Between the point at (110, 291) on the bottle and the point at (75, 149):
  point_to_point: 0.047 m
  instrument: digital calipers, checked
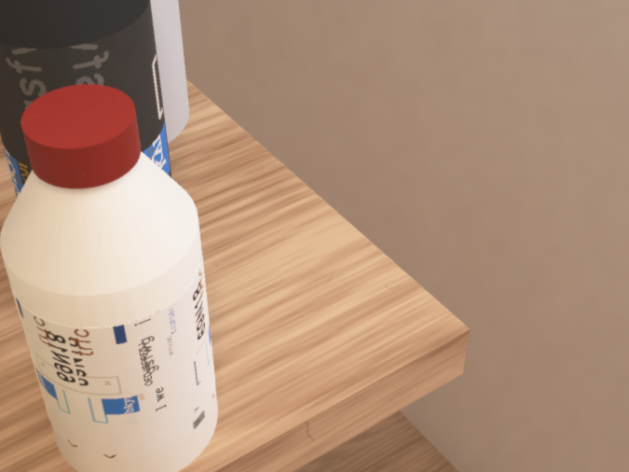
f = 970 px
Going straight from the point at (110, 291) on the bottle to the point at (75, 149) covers 0.047 m.
